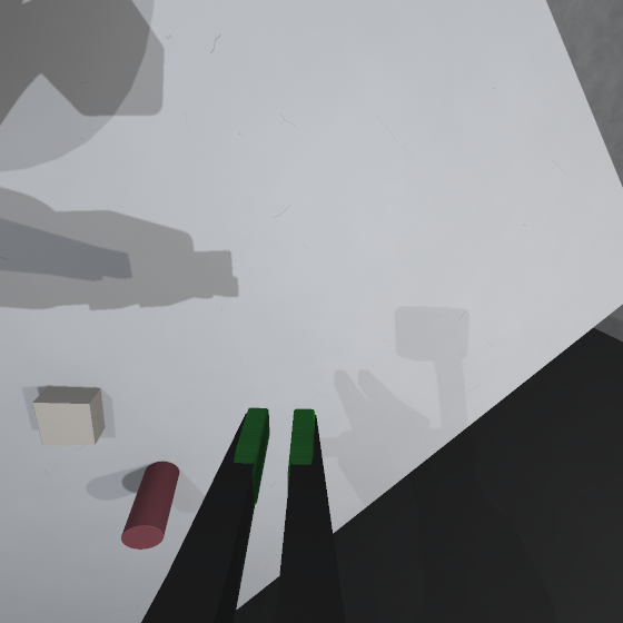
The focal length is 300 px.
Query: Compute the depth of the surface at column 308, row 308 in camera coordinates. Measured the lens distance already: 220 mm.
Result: 220 mm.
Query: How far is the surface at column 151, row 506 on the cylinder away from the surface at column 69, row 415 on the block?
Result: About 90 mm.
